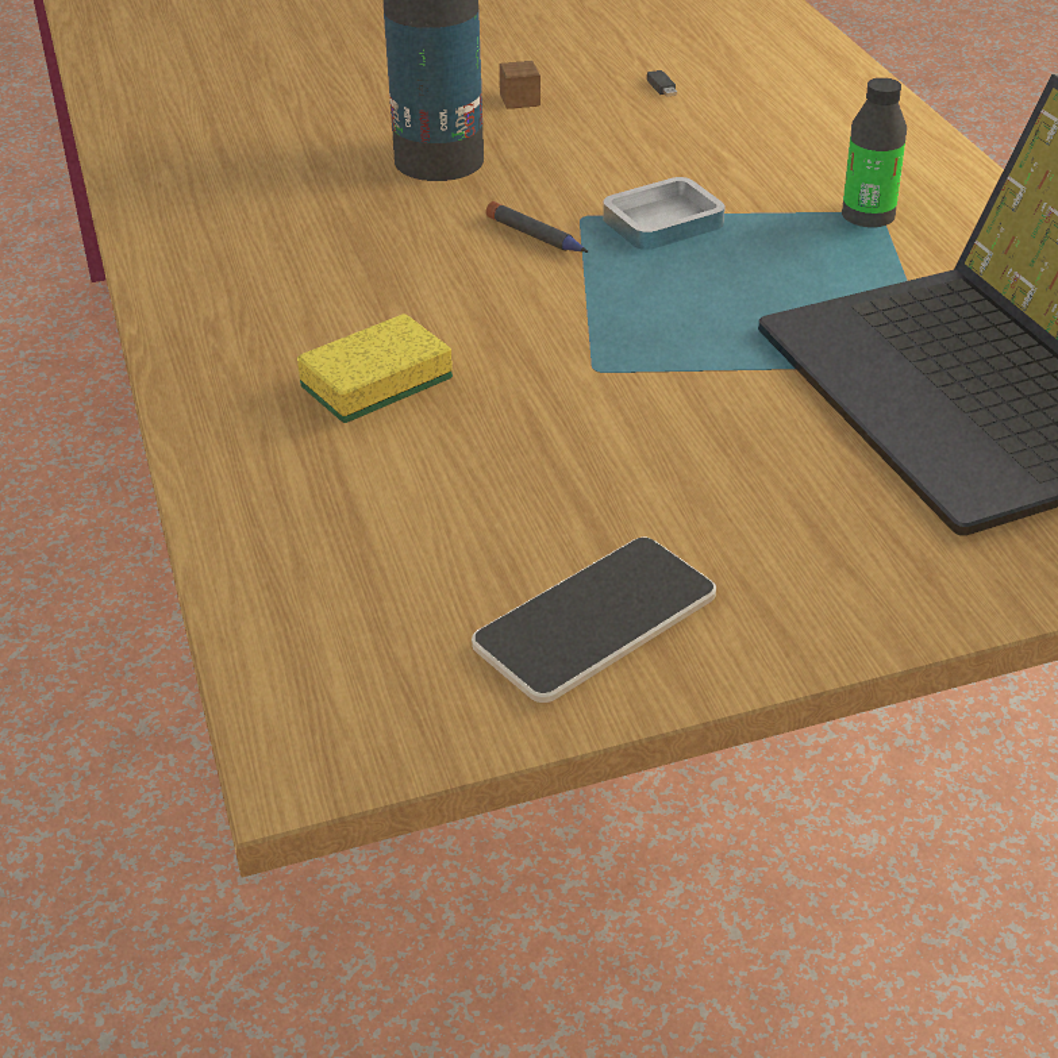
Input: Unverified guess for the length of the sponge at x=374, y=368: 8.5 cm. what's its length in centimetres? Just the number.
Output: 11
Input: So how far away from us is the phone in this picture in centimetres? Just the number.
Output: 108.2
